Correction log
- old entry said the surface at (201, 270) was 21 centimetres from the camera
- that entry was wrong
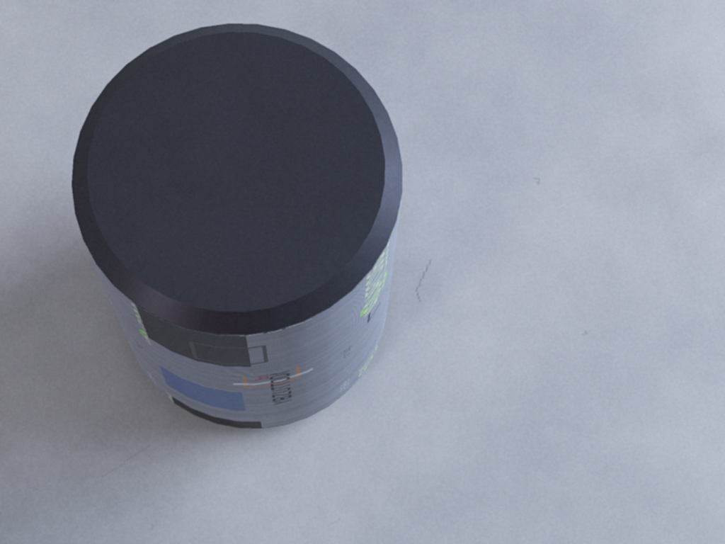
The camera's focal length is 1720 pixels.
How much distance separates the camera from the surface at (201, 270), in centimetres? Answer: 37.3
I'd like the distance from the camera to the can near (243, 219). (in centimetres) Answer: 37.6
